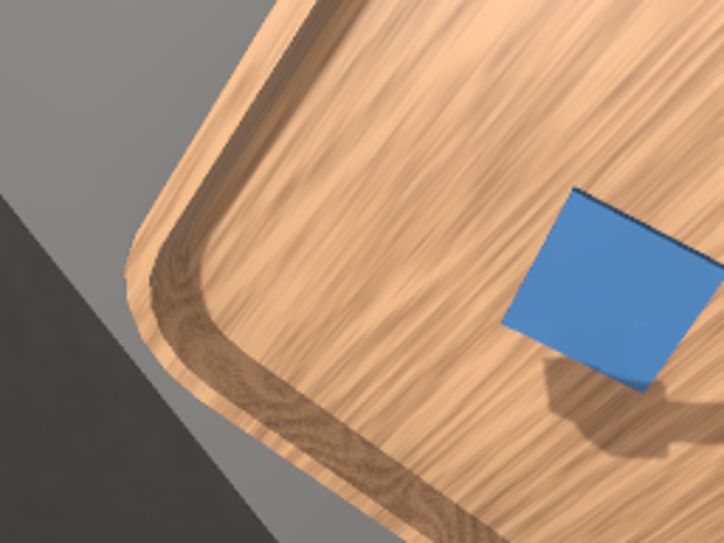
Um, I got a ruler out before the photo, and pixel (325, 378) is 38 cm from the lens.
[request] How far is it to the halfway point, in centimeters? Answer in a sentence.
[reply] That would be 19 cm.
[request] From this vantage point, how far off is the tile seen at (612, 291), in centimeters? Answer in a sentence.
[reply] In camera coordinates, the tile seen at (612, 291) has a depth of 29.8 cm.
